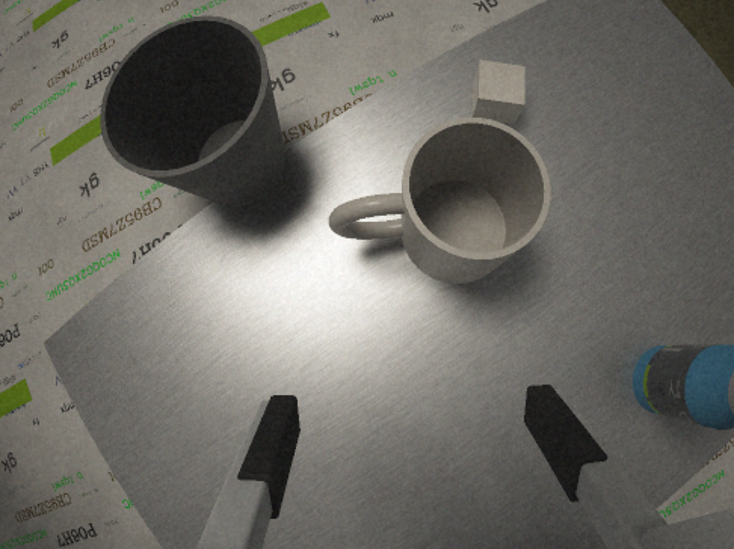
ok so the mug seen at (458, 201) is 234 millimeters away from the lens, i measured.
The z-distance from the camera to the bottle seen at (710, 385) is 155 millimeters.
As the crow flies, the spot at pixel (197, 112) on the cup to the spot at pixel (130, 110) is 45 millimeters.
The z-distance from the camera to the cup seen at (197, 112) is 227 millimeters.
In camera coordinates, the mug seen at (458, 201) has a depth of 234 millimeters.
